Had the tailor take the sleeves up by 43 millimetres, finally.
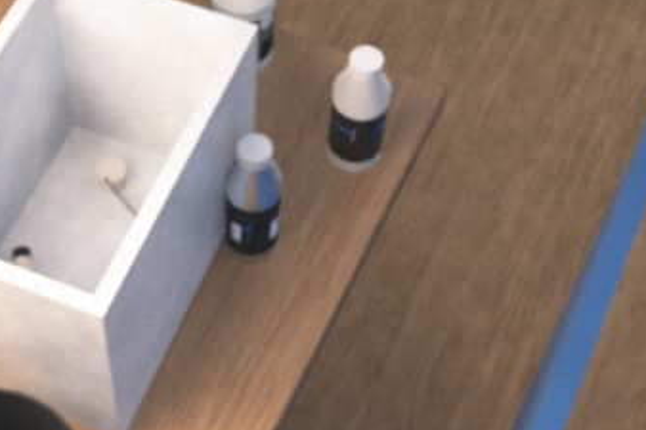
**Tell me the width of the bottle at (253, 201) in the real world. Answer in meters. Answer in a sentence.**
The width across the bottle at (253, 201) works out to 0.047 m.

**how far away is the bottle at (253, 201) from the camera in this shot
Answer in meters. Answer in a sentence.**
The depth of the bottle at (253, 201) is 1.129 m.

